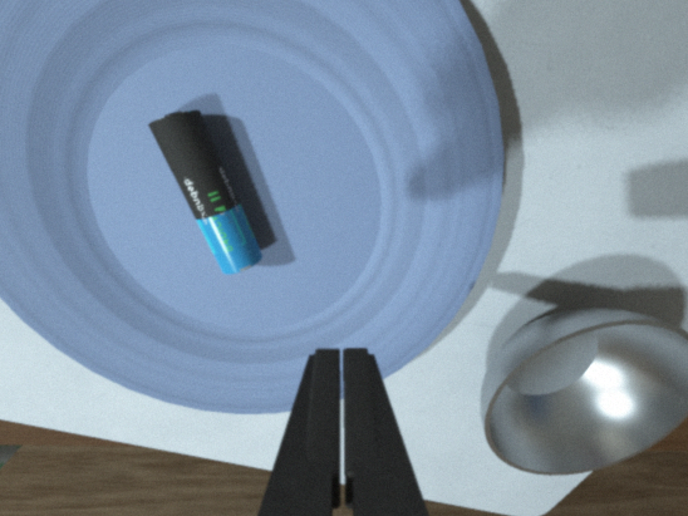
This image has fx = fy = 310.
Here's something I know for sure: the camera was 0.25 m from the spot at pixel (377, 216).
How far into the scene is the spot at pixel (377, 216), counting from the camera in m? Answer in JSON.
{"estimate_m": 0.25}
